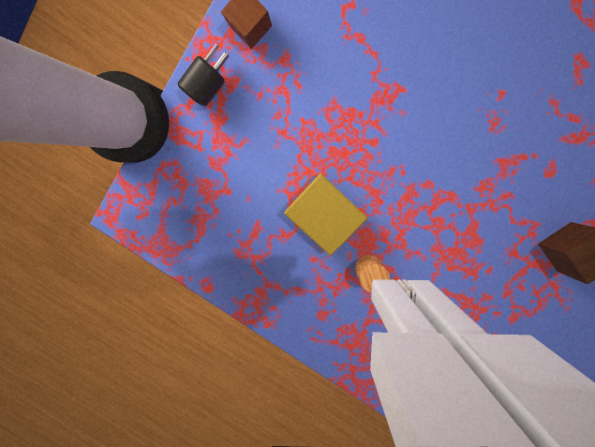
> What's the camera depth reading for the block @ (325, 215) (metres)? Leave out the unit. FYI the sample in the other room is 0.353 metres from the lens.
0.311
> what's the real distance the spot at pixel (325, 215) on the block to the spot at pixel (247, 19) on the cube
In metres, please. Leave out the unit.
0.194
